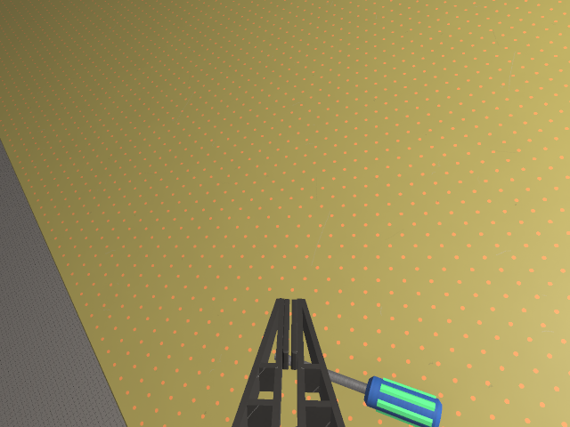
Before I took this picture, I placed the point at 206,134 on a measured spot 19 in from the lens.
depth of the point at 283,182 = 16.4 in
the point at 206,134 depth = 19 in
